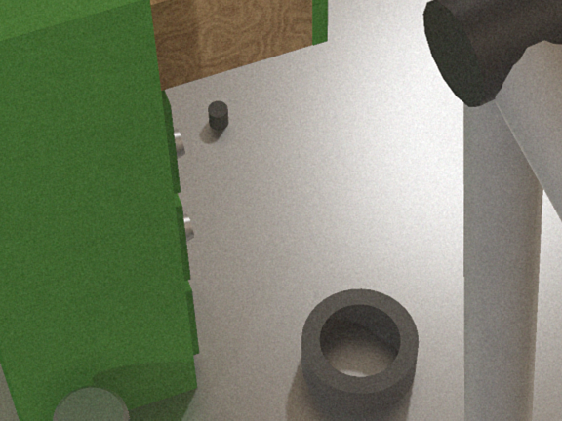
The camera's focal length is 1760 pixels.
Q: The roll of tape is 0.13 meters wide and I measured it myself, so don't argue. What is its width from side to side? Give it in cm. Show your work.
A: Physical size = 13.0 cm (from the question)
No estimate is needed, so the answer is 13.0 cm.
